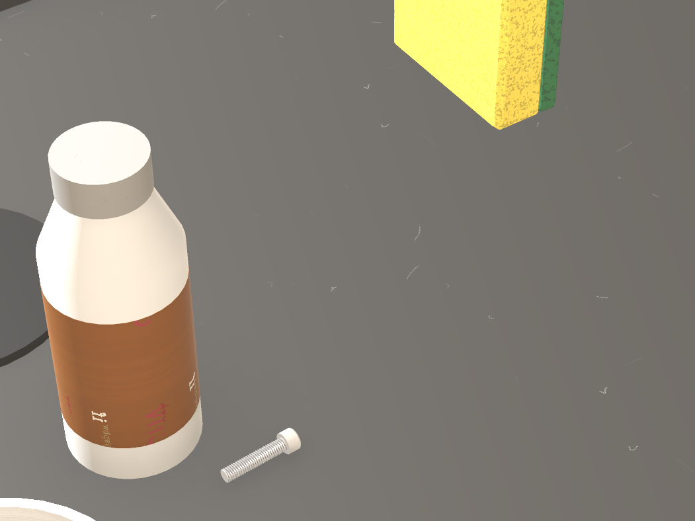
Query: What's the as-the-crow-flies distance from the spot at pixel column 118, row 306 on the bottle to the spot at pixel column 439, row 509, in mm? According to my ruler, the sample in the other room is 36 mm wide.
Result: 125
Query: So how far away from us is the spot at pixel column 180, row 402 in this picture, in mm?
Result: 580
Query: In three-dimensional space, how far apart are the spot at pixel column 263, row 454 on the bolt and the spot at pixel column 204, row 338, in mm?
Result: 65
